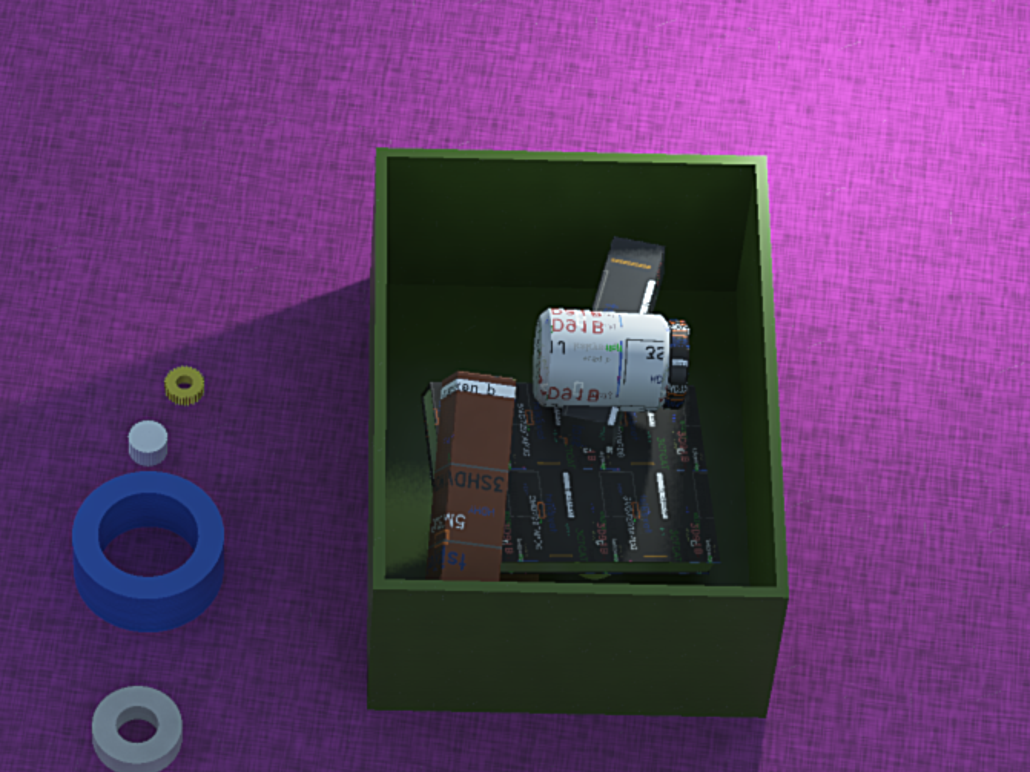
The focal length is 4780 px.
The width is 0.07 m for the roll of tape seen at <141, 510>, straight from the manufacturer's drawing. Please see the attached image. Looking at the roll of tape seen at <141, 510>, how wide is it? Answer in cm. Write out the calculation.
Physical span ≈ 7.0 cm (from the question)
So the width is 7.0 cm.
